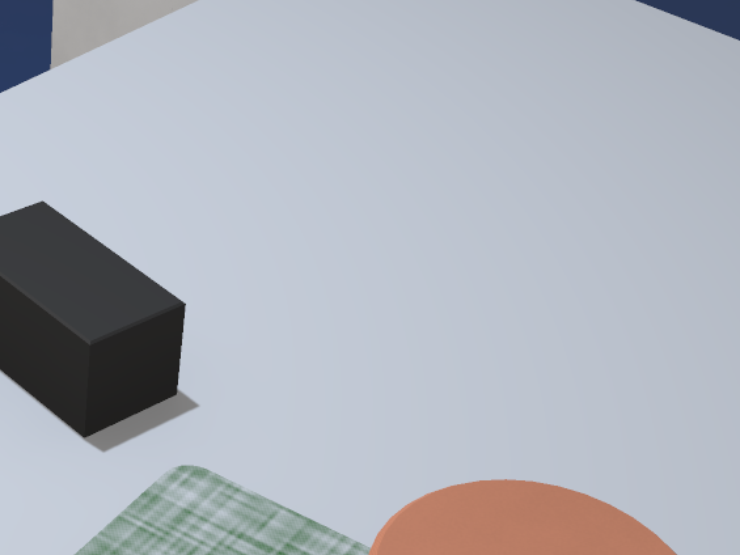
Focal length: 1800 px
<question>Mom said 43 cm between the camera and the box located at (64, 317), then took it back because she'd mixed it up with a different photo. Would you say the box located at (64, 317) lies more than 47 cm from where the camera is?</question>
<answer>yes</answer>
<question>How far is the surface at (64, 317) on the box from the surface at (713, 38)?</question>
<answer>45.3 cm</answer>
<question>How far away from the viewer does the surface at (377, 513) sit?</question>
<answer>57.3 cm</answer>
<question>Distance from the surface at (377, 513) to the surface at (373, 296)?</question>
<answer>12.3 cm</answer>
